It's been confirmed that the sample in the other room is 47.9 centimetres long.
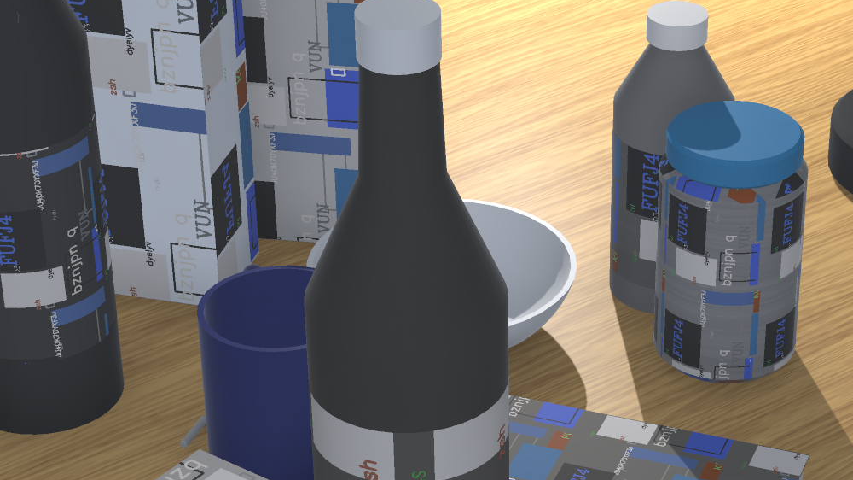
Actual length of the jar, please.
around 13.7 centimetres
